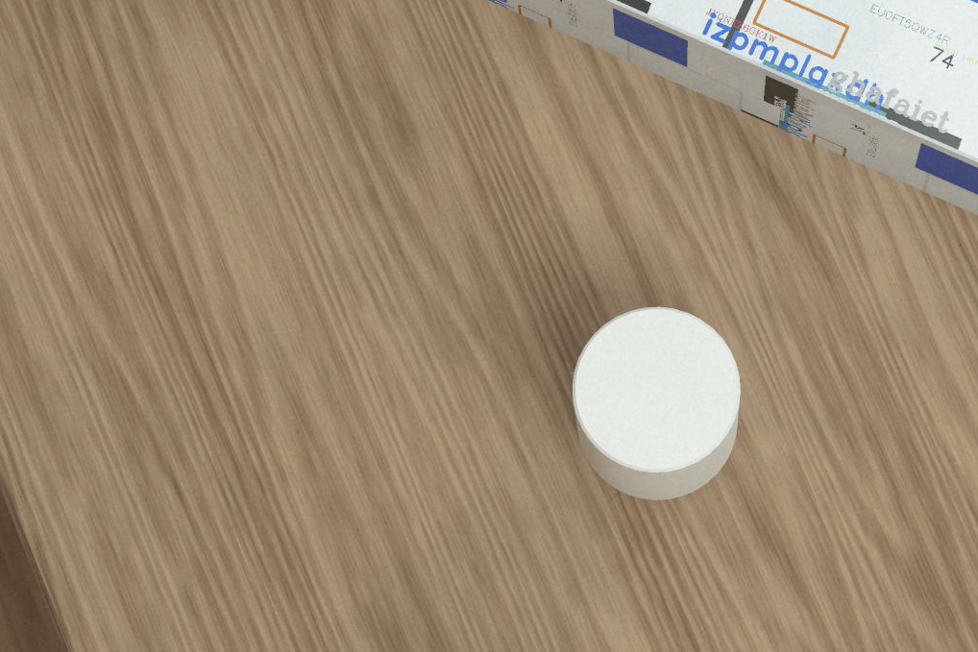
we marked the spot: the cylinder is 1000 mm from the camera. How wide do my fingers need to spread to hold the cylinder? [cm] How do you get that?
Depth ~ 100.0 cm (given)
Opposite edges: (574, 403), (739, 403)
Apparent size = 739 - 574 = 165 px
Focal length ~ 3830 px
Physical size = depth * apparent size / focal length = 100.0 * 165 / 3830 = 4.3 cm
